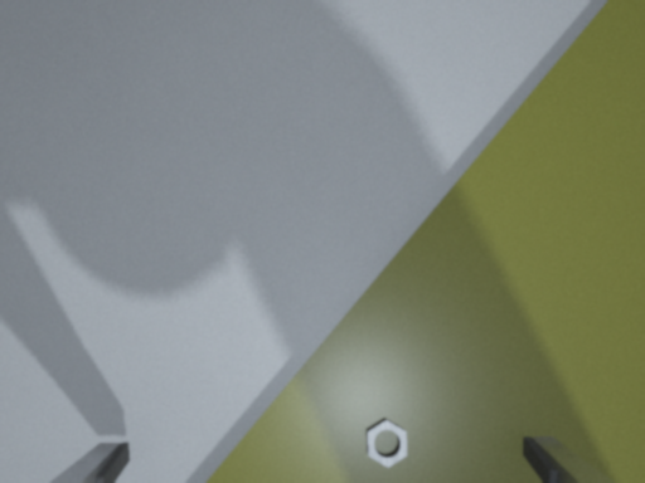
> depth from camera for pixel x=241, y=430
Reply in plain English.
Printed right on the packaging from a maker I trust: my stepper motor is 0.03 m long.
0.129 m, roughly.
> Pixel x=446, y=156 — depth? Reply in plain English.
0.144 m.
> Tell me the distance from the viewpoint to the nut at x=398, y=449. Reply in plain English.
Approximately 0.122 m.
